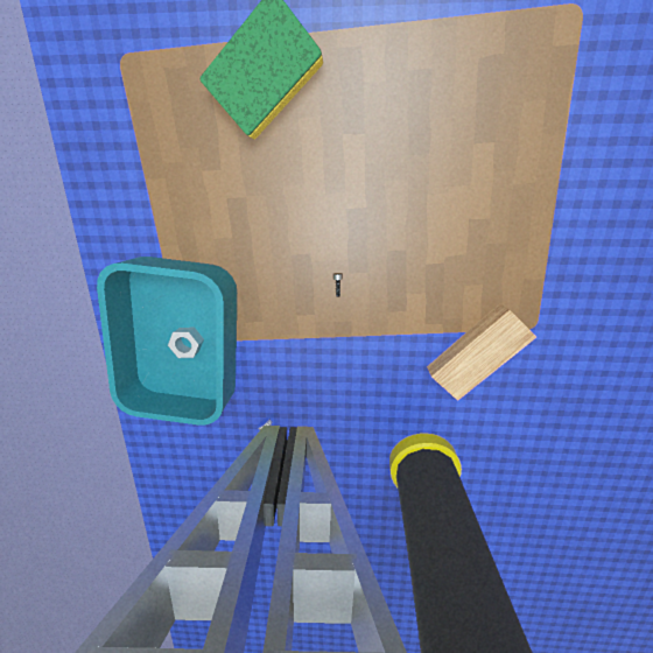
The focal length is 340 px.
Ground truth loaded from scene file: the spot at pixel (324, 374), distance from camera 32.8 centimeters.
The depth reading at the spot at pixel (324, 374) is 32.8 centimeters.
